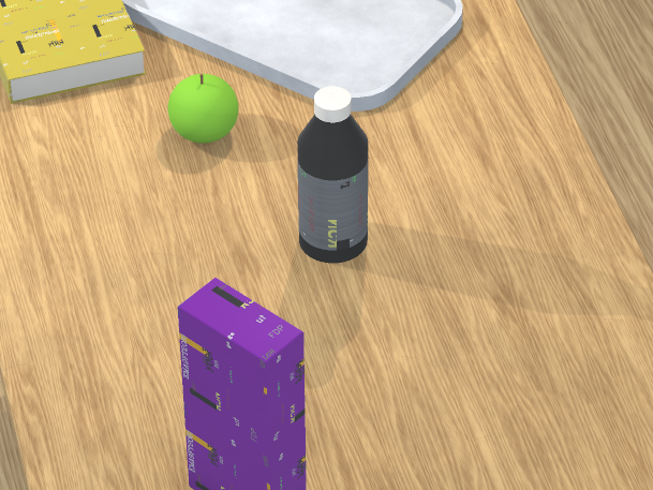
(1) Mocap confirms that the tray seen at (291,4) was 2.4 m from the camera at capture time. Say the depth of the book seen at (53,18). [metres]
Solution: The book seen at (53,18) has a depth from the camera of 2.3 m.
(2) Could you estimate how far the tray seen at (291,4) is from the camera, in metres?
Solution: The tray seen at (291,4) is at a depth of 2.4 m.
